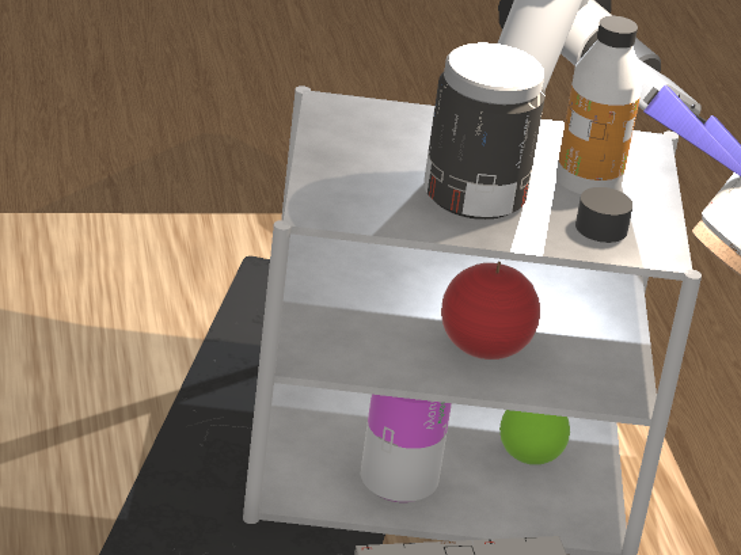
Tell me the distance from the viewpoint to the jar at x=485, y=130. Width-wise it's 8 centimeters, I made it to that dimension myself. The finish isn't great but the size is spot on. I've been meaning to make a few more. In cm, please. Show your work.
True size = 8.0 cm (as stated)
Endpoints: (433, 122), (536, 139)
Size in the image = sqrt((536 - 433)**2 + (139 - 122)**2) = 104 px
Focal length ~ 2130 px
Depth = focal length * true size / size in the image = 2130 * 8.0 / 104 = 163.8 cm
